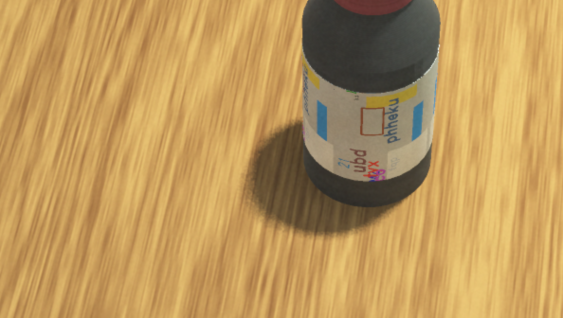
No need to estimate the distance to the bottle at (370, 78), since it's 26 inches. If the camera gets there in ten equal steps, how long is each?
2.6 inches.
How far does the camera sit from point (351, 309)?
27.1 inches.
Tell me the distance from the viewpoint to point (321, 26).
26 inches.
